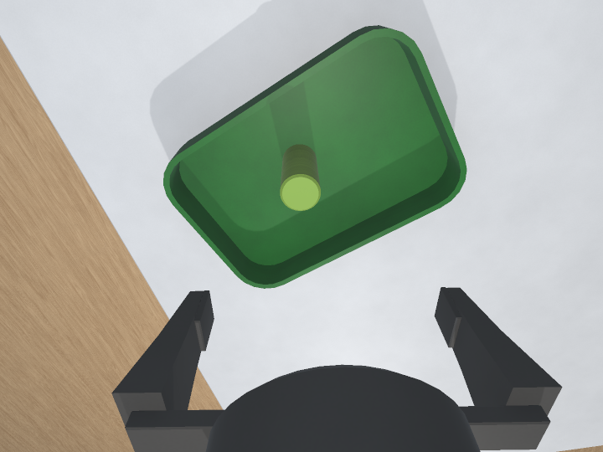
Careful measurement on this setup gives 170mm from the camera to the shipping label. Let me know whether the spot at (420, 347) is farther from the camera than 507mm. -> no
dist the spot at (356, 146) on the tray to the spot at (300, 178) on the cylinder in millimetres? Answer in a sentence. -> The straight-line distance between the spot at (356, 146) on the tray and the spot at (300, 178) on the cylinder is 70mm.
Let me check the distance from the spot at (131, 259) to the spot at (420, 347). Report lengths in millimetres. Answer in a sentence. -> The spot at (131, 259) and the spot at (420, 347) are 1350mm apart.
